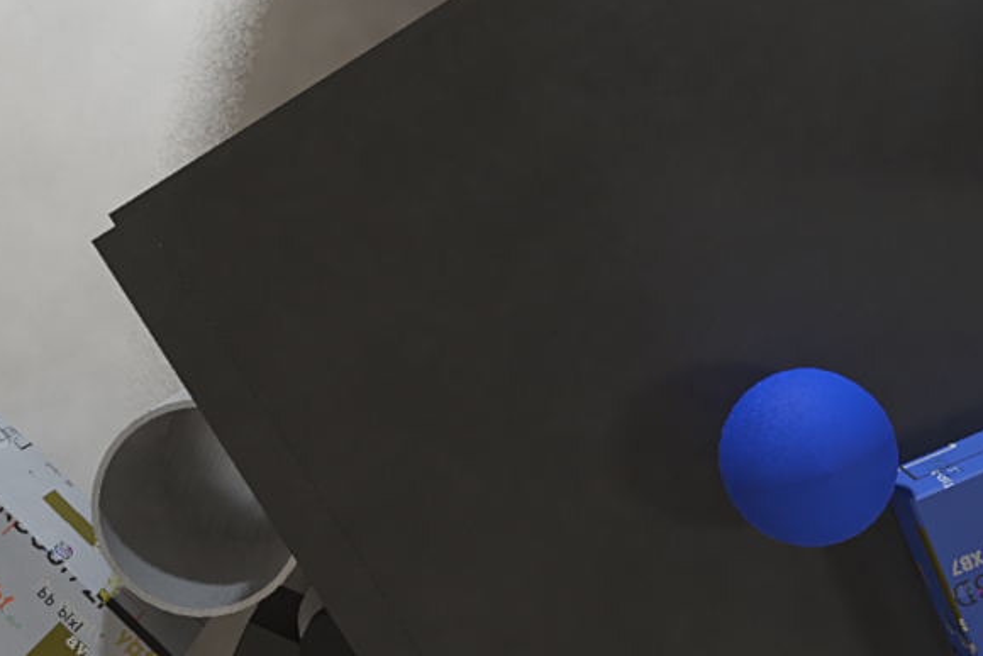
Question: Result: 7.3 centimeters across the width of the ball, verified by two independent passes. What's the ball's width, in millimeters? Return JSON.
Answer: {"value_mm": 73}

